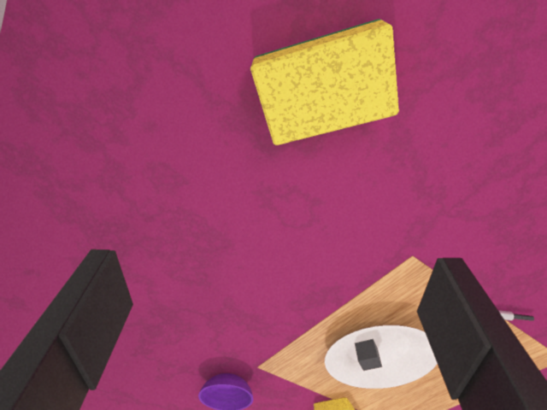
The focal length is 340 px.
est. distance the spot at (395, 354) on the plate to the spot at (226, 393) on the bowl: 28 centimetres
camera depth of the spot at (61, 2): 25 centimetres
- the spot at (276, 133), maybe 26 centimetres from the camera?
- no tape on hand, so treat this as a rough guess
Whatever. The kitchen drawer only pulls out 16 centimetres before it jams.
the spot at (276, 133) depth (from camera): 27 centimetres
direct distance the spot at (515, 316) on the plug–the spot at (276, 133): 39 centimetres
